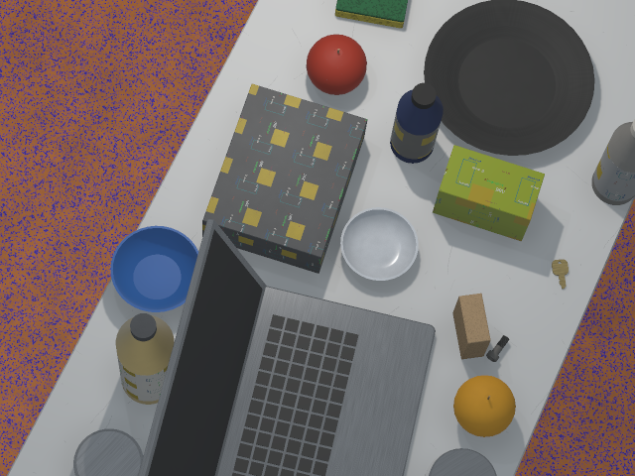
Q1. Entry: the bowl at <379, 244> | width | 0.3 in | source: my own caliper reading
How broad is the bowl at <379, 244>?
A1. That 0.3 in doesn't fit this picture. I'd estimate 0.3 feet.

